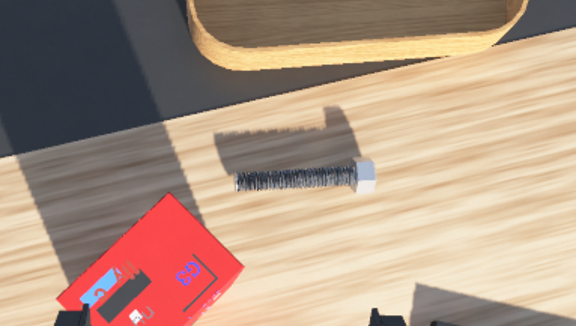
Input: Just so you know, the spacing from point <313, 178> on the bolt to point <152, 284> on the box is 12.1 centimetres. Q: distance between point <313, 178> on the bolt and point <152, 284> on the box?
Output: Straight line: 12.1 centimetres.
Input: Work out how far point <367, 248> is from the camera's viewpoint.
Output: It's 39.3 centimetres away.
